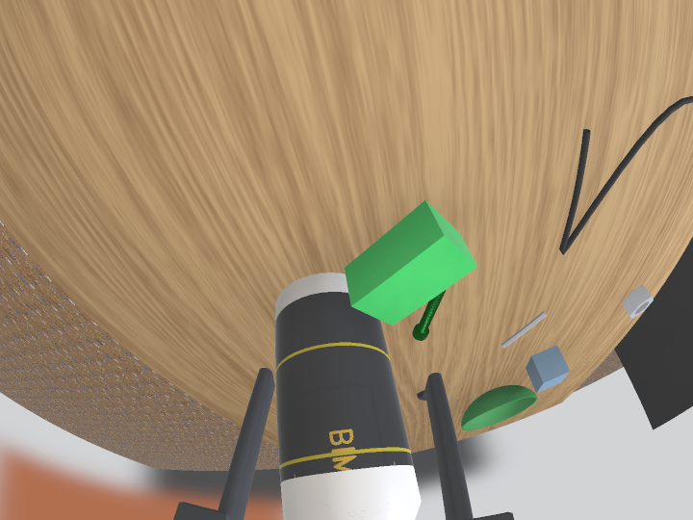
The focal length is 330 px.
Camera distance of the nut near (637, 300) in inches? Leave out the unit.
11
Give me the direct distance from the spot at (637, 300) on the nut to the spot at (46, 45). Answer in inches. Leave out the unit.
21.2
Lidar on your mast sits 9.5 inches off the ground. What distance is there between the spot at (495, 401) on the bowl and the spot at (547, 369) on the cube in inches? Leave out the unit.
3.2
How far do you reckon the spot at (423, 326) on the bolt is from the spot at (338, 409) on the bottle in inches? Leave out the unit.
4.7
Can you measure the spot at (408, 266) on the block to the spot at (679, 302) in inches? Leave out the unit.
29.4
